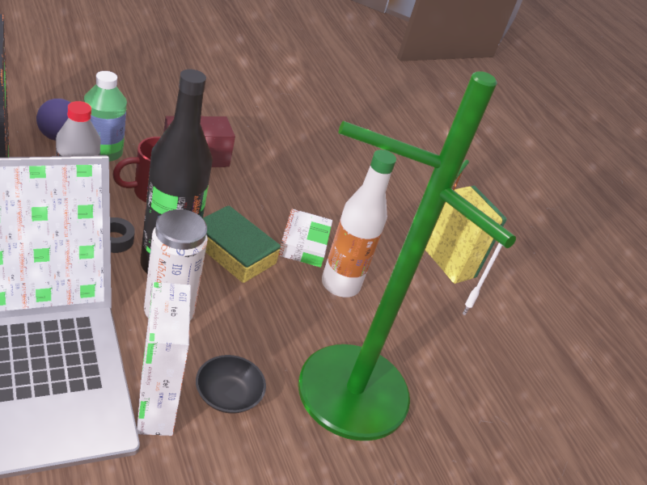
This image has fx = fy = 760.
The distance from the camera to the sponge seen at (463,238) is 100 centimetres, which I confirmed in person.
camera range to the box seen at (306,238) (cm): 130
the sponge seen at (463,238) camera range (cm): 100
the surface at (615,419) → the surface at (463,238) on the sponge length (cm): 44
